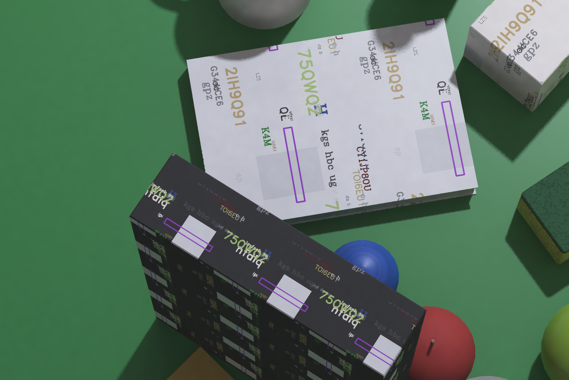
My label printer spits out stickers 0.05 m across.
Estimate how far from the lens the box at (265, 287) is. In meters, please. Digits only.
1.43
